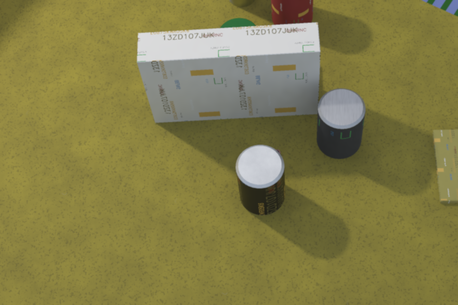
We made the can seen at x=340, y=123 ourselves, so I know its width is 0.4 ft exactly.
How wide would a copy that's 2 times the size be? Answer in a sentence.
It works out to 0.8 ft.
